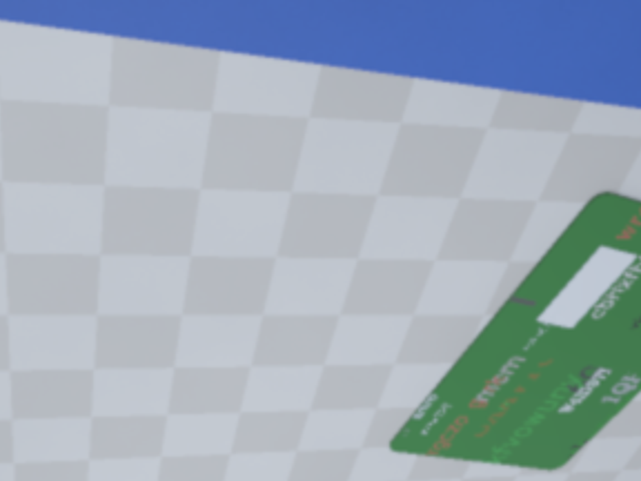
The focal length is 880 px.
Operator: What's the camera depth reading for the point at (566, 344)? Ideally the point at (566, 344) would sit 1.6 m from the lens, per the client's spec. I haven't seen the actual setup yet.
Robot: 0.198 m
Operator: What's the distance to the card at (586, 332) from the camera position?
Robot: 0.196 m
